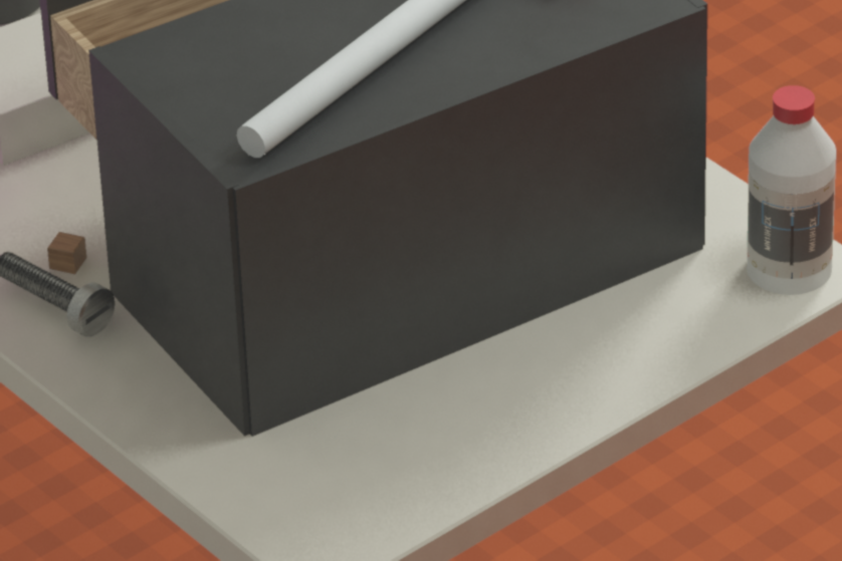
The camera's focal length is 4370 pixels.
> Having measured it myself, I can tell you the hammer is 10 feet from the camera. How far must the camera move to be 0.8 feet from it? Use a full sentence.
That comes to 9.2 feet.
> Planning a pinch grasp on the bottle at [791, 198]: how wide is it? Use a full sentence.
The width across the bottle at [791, 198] works out to 0.2 feet.
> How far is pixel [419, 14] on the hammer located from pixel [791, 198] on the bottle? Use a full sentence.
The direct distance between pixel [419, 14] on the hammer and pixel [791, 198] on the bottle works out to 1 foot.
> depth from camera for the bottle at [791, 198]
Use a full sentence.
The distance from the camera to the bottle at [791, 198] is 10.2 feet.
